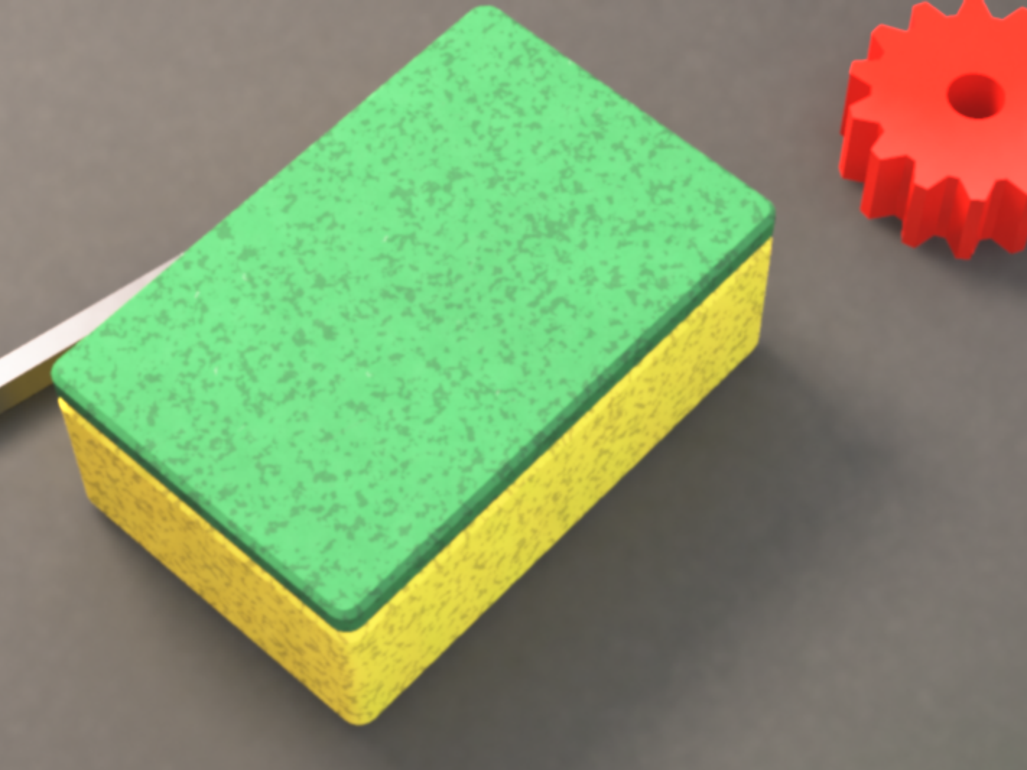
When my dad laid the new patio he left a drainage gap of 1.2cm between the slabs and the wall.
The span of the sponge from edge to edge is 7cm.
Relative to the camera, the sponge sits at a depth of 37cm.
